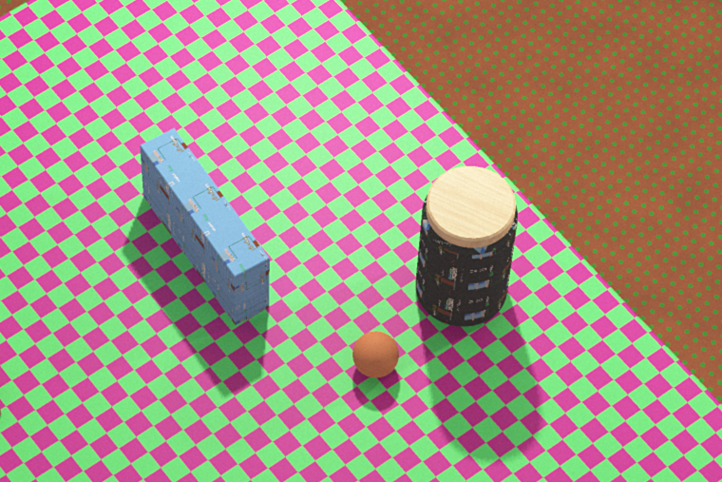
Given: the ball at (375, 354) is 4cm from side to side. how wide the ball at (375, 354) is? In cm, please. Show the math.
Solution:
Real size: about 4.0 cm, as given
Answer: 4.0 cm
